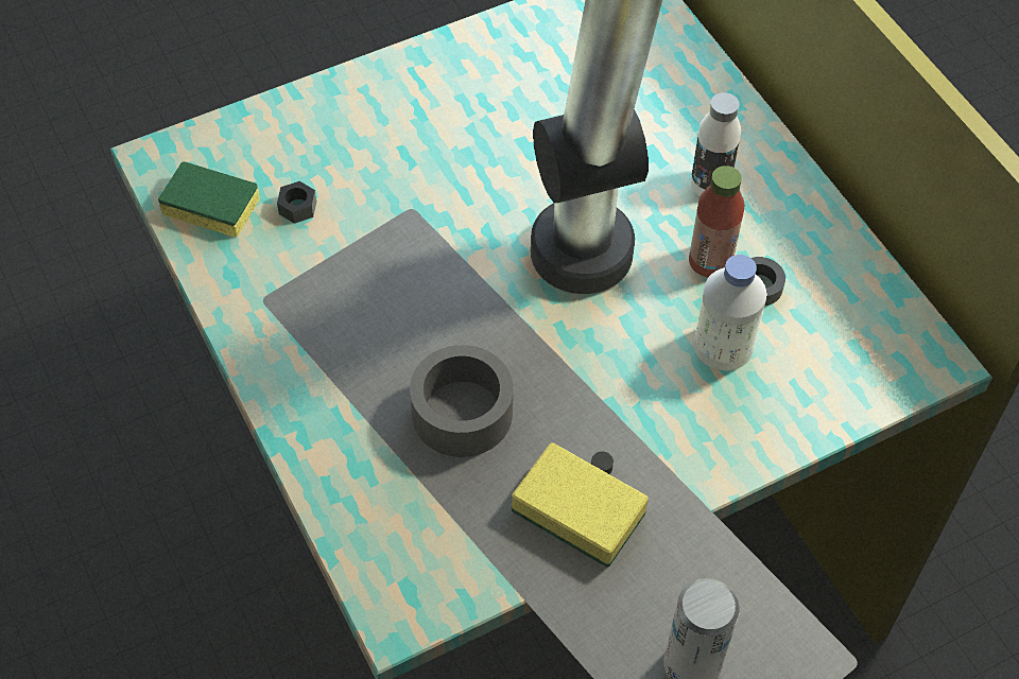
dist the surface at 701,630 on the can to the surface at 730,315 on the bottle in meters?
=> Roughly 0.35 meters.
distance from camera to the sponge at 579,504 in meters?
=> Depth: 1.52 meters.
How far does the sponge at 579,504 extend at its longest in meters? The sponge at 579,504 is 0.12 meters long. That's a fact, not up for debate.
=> 0.12 meters.
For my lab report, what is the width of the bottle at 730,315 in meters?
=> 0.06 meters
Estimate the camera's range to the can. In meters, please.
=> That's 1.39 meters.
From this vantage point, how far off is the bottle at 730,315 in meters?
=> 1.63 meters from the camera.
